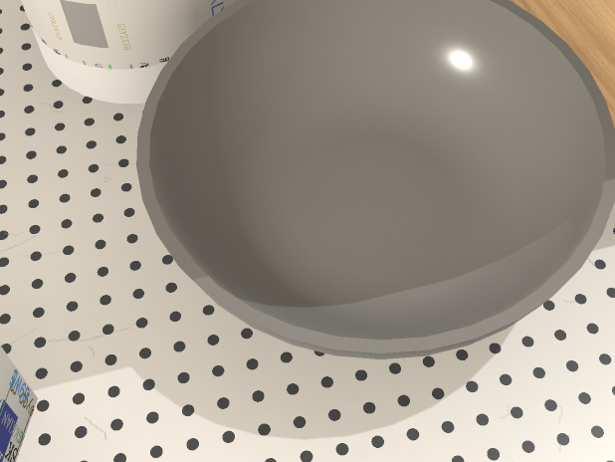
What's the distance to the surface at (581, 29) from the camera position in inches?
10 in.
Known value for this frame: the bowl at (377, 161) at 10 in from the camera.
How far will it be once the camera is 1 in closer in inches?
9 in.
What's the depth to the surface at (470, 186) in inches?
10 in.
